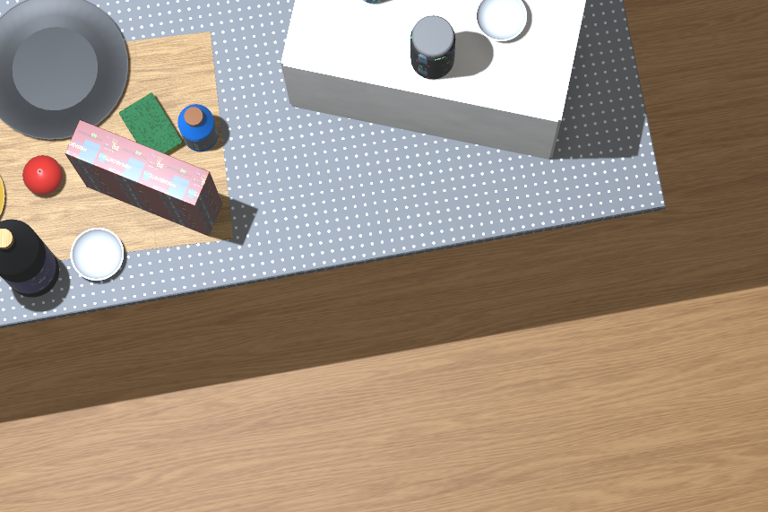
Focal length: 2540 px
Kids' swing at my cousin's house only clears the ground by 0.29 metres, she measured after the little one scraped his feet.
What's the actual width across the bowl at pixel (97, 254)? About 0.09 metres.
